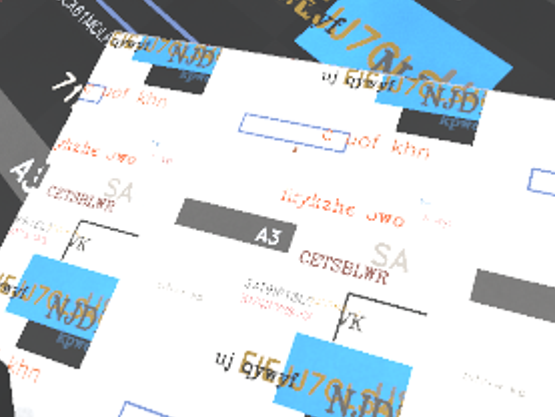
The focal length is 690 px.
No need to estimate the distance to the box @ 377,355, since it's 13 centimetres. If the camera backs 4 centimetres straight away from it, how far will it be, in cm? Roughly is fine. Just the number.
17

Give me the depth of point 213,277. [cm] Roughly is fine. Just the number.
15

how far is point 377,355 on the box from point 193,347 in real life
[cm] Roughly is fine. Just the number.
4

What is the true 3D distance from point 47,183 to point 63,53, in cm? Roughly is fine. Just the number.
11

